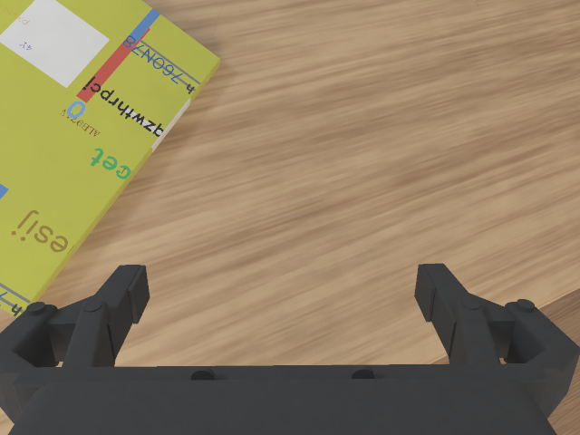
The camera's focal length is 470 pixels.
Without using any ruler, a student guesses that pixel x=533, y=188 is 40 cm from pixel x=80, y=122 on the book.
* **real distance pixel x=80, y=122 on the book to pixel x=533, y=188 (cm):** 37
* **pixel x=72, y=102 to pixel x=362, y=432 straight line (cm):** 29
